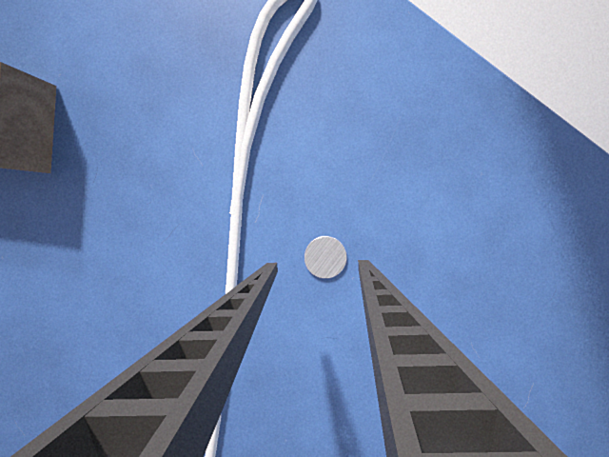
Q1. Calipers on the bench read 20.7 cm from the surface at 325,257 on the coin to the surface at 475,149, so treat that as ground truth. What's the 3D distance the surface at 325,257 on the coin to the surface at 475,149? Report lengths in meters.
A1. 0.207 m.

